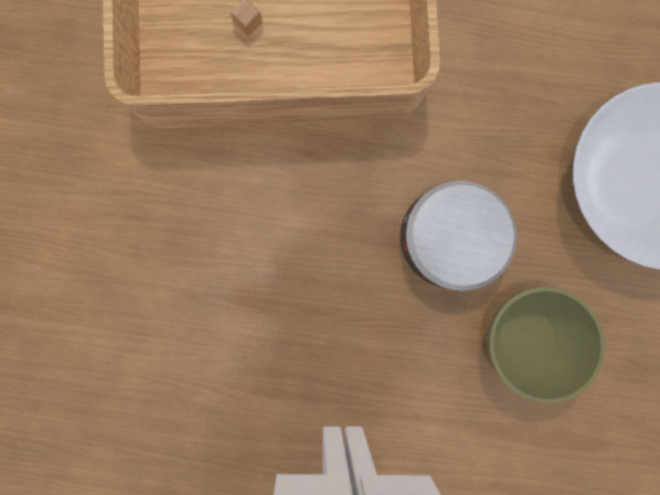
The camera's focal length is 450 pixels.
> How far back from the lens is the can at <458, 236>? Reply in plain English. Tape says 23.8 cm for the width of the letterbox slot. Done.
About 34.6 cm from the camera.
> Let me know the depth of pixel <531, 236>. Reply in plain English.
About 38.4 cm.
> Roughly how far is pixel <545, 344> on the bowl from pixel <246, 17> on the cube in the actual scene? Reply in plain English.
36.4 cm or so.
